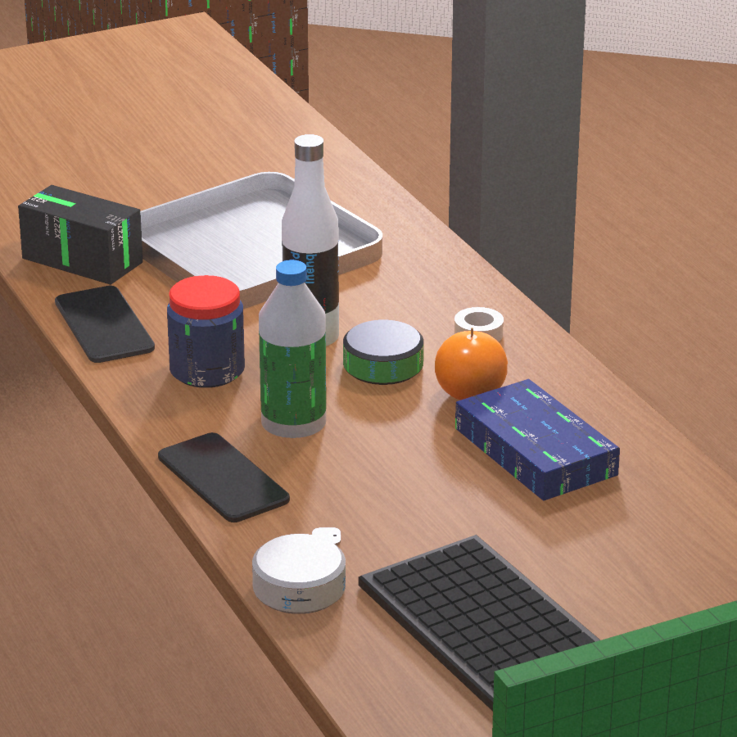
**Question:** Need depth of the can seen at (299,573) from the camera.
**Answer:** 2.2 metres

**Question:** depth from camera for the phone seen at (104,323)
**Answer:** 2.7 metres

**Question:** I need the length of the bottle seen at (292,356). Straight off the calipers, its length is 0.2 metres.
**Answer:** 0.2 metres

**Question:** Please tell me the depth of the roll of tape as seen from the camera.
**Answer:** 2.9 metres

